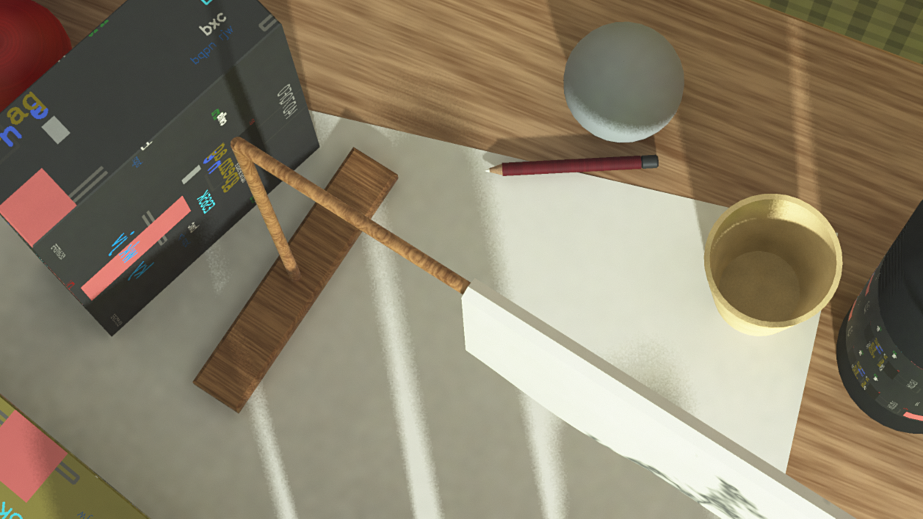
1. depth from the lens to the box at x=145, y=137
approximately 109.7 centimeters
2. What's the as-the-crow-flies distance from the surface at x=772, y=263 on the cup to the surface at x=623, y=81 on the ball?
approximately 13.5 centimeters
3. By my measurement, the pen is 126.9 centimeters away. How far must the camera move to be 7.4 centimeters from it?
119.5 centimeters
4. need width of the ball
approximately 6.4 centimeters
